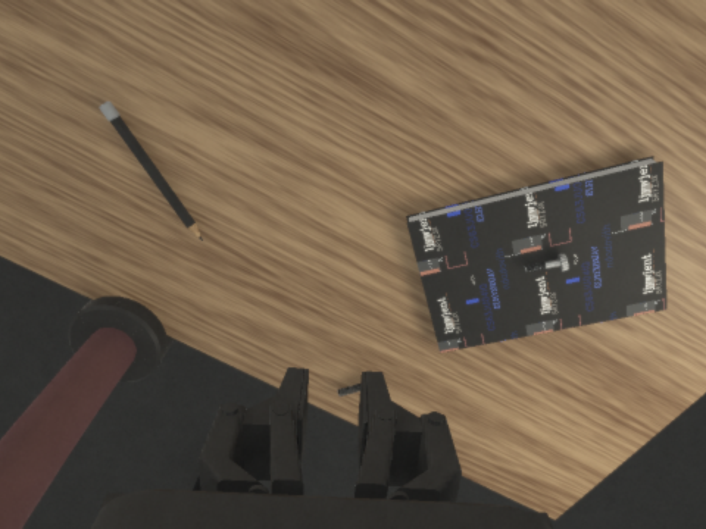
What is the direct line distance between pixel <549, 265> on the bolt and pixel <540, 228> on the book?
They're about 3.1 cm apart.
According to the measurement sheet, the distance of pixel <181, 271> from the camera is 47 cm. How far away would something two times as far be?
It works out to 94 cm.
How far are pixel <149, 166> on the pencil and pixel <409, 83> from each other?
Straight line: 21.8 cm.
